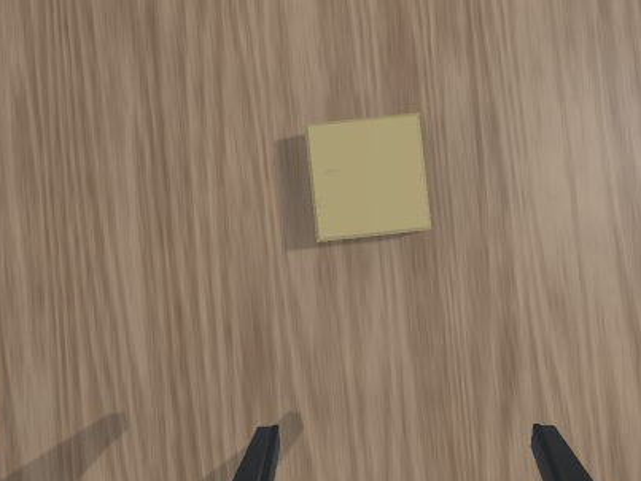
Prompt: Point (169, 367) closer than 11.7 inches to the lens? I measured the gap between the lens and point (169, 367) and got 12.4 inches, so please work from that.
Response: nope

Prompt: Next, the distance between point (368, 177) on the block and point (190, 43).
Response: about 4.3 inches

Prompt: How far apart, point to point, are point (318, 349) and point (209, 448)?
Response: about 2.7 inches

